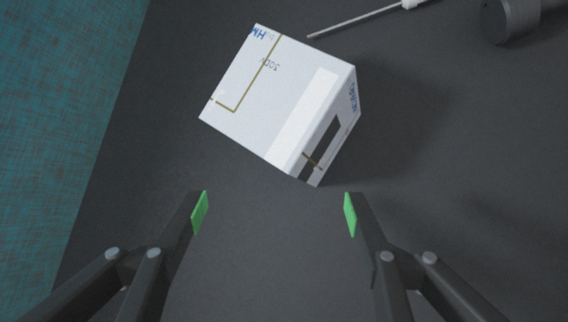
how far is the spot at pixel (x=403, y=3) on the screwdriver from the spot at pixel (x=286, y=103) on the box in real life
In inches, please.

5.9 inches

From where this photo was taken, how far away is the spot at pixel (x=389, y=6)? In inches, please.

9.4 inches

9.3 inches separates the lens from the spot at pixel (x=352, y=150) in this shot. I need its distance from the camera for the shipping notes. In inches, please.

9.3 inches

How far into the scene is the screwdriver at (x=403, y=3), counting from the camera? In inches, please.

9.3 inches

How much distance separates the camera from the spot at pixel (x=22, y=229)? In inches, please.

15 inches

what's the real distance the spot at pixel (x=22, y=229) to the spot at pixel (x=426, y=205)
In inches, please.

19 inches

